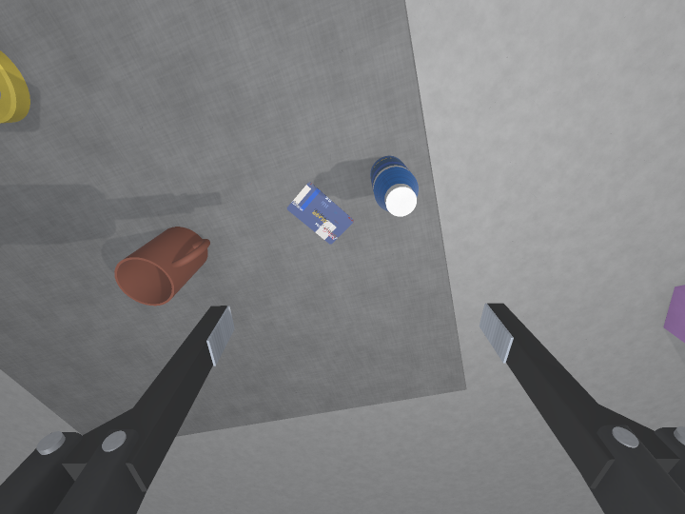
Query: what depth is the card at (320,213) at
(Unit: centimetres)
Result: about 41.6 centimeters
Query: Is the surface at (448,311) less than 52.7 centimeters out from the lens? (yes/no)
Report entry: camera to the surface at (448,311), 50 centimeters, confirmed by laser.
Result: yes
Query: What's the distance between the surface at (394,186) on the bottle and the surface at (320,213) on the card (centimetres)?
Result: about 16 centimeters
